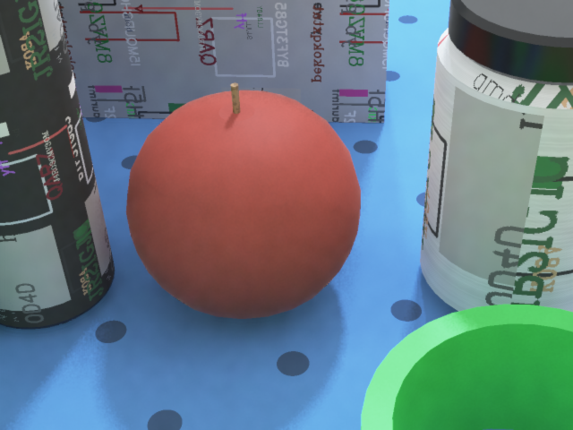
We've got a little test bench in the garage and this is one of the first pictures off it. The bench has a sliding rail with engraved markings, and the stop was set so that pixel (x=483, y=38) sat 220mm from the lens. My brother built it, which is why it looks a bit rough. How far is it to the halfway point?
Going by the figure you gave, it's 110mm.

